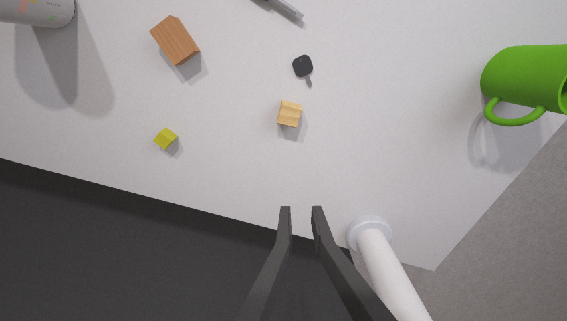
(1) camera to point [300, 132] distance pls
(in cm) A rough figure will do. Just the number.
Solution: 38
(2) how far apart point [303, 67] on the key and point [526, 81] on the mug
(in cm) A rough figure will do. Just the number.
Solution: 28
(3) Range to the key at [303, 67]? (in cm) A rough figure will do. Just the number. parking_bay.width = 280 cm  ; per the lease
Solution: 34
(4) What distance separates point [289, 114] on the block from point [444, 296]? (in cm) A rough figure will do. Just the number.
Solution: 219
